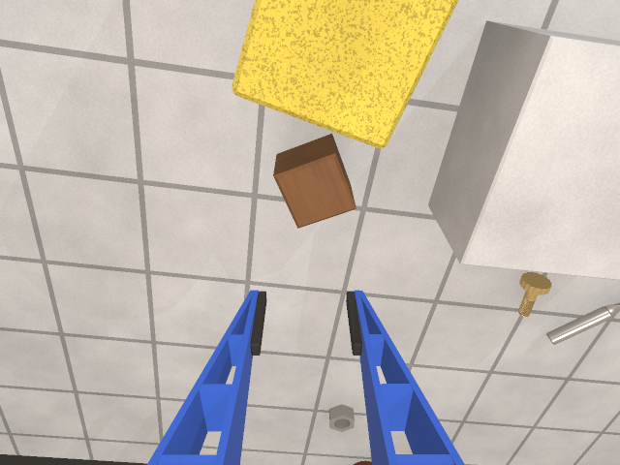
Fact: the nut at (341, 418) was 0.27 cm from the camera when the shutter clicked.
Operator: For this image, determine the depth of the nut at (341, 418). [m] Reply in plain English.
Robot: It looks closer to 0.271 m, so I'd double-check that 0.27 cm.
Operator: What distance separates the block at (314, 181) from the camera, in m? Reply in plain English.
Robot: It's about 0.162 m away.
